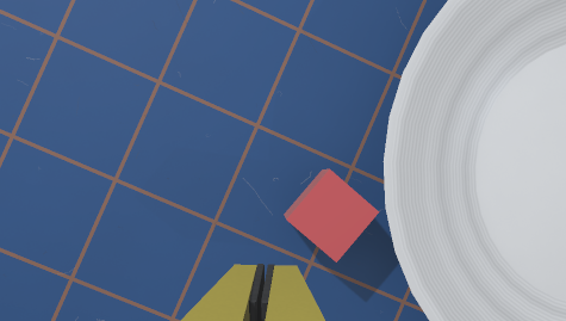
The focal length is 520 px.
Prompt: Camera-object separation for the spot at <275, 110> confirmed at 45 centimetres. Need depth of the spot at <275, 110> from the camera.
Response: 45 centimetres

